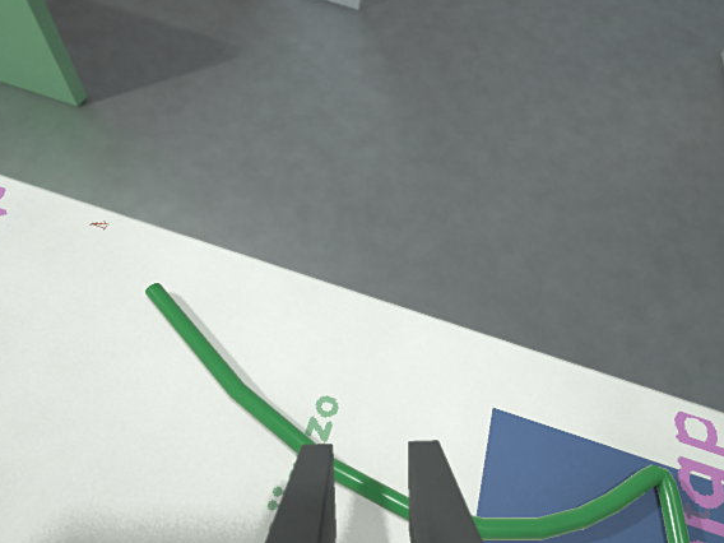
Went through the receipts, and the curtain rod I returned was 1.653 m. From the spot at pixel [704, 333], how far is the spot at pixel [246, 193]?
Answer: About 1.08 m.
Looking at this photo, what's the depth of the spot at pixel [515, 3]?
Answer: About 1.717 m.
